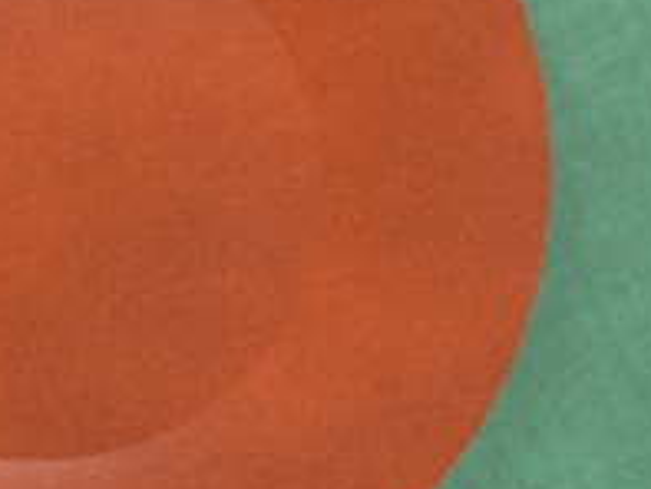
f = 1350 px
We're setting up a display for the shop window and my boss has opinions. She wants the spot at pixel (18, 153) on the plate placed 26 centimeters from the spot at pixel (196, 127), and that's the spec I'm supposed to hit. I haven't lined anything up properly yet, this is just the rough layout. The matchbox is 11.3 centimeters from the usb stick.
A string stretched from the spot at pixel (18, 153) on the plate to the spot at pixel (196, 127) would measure 4.1 centimeters.
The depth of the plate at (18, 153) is 30 centimeters.
